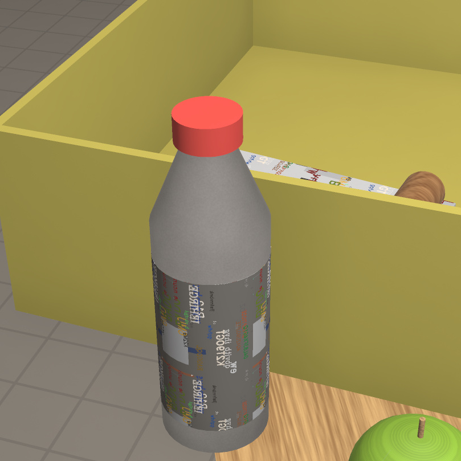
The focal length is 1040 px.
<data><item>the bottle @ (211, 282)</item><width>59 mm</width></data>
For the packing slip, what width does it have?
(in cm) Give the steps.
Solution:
Physical span: about 5.9 cm (as stated)
Answer: 5.9 cm
